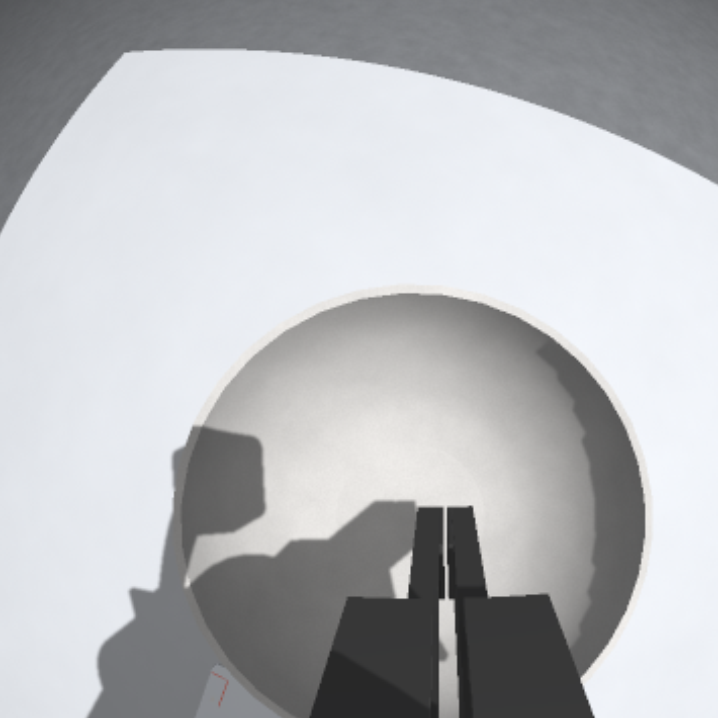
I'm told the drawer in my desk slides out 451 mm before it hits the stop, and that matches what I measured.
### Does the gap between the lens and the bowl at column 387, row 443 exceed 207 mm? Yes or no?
no

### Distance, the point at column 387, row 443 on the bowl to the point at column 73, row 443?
about 150 mm

